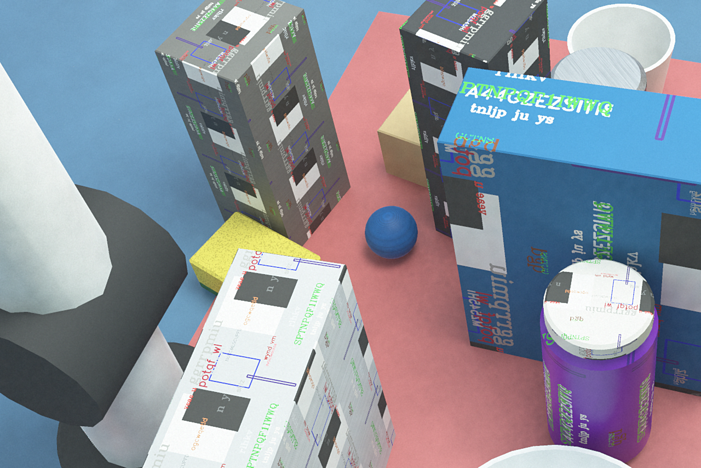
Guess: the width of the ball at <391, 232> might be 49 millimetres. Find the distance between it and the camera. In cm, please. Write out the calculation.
Real size ≈ 3.9 cm
Endpoints: (365, 232), (417, 232)
Size in the image = 417 − 365 = 52 px
Focal length ≈ 1150 px
Distance from the camera = focal length × real size / size in the image = 1150 × 3.9 / 52 = 86.2 cm
